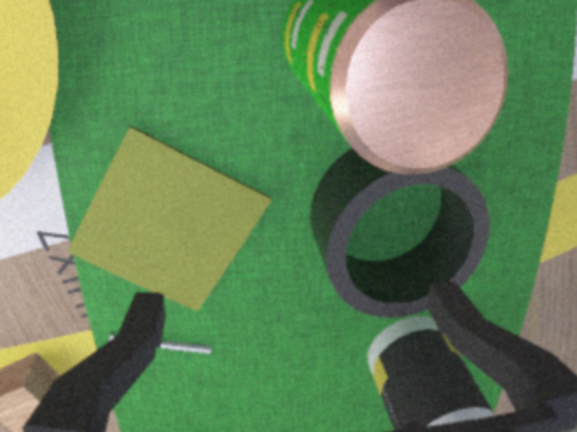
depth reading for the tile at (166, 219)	30.3cm.
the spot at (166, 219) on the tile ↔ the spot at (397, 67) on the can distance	18.4cm.
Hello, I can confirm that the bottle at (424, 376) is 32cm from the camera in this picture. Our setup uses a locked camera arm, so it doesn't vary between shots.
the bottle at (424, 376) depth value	32cm.
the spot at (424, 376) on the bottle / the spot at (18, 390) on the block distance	26.5cm.
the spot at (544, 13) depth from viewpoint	28.2cm.
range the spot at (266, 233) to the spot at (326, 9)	16.1cm.
